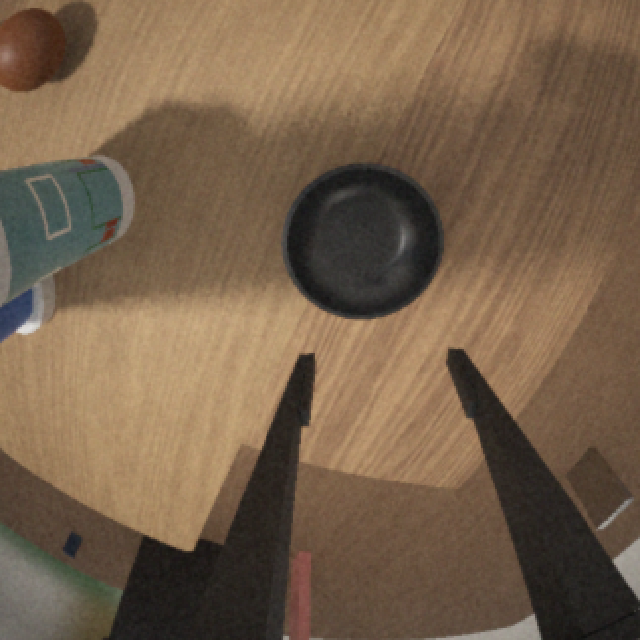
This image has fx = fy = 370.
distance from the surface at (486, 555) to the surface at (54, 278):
114 inches
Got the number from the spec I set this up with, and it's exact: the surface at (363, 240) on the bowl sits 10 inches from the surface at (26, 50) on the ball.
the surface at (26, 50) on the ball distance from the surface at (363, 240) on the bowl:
10 inches
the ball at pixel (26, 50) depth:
5 inches
